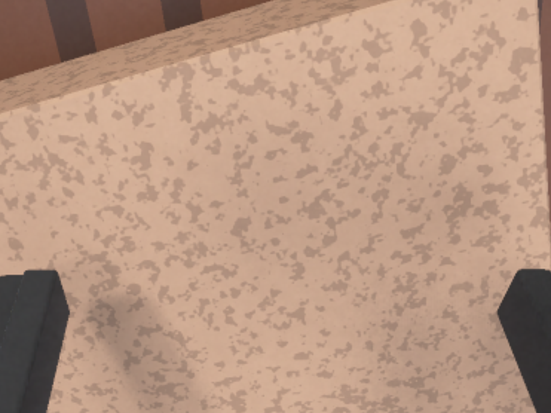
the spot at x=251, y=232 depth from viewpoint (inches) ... 5.1
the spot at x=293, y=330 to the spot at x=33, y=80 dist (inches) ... 3.3
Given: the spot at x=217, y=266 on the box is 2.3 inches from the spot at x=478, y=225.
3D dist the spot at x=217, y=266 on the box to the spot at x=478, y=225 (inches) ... 2.3
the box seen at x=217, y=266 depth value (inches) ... 5.3
